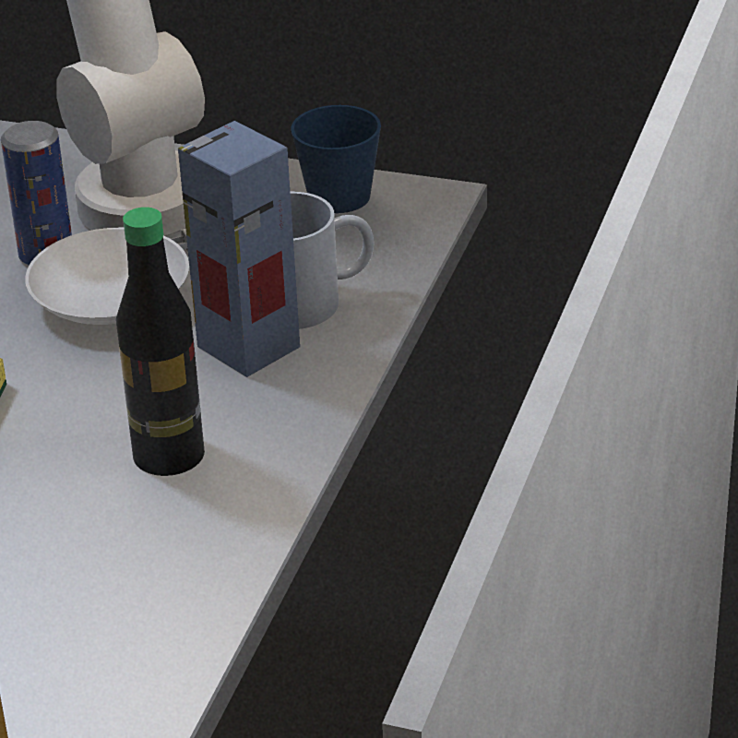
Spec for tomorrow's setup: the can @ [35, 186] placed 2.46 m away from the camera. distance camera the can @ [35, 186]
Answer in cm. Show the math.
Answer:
Physical size ≈ 11.9 cm
Endpoints: (26, 121), (46, 247)
Size in the image = sqrt((46 - 26)^2 + (247 - 121)^2) = 128 px
Focal length ≈ 2160 px
Depth = focal length * physical size / size in the image = 2160 * 11.9 / 128 = 200.8 cm
